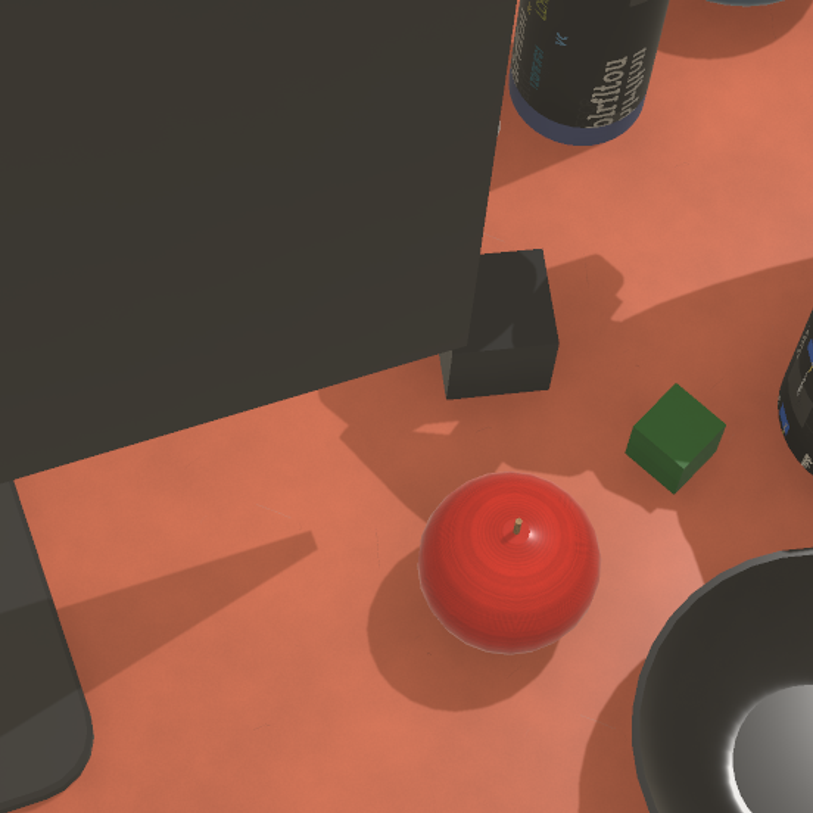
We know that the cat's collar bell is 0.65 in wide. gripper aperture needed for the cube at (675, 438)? Roughly 1.2 in.
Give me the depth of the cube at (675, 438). Roughly 38.8 in.
